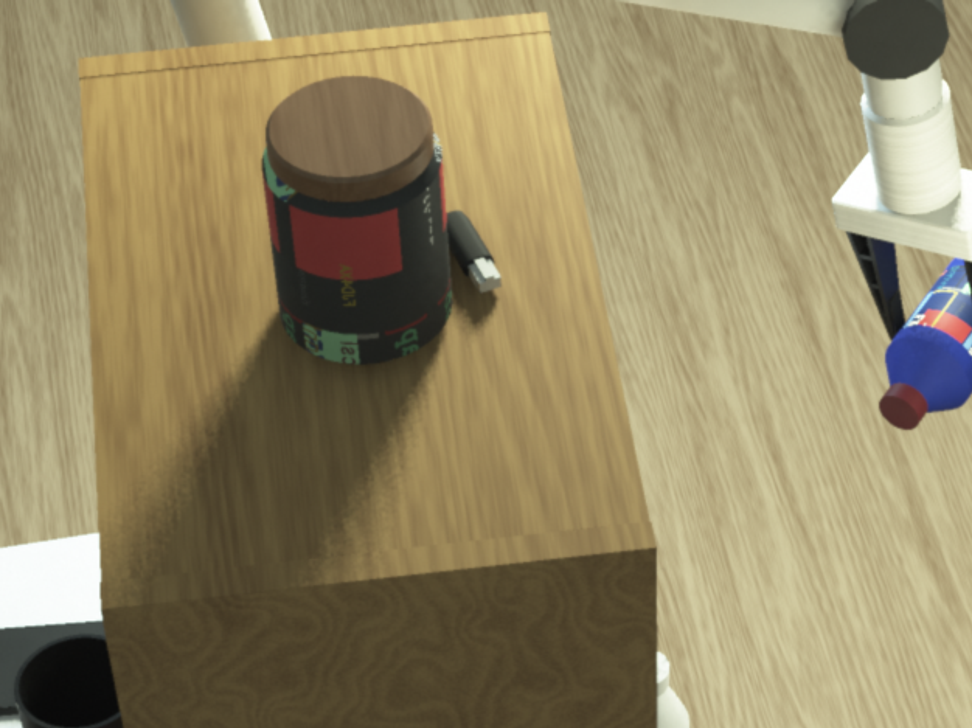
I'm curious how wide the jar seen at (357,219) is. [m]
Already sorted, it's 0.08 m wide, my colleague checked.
0.08 m.
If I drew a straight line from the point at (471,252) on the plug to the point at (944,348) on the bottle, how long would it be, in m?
Around 0.57 m.
